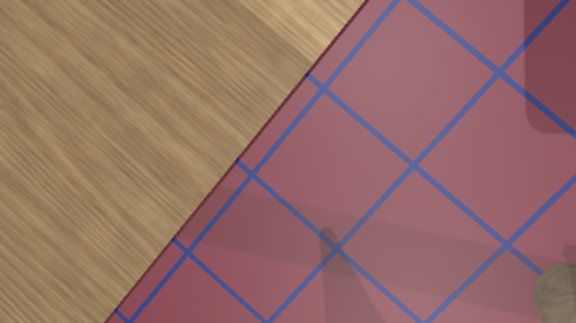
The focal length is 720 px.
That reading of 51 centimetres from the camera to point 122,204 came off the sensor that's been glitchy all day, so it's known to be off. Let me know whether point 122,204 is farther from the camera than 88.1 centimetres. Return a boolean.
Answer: True
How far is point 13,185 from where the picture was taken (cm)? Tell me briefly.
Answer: Roughly 113.8 centimetres from the viewpoint.
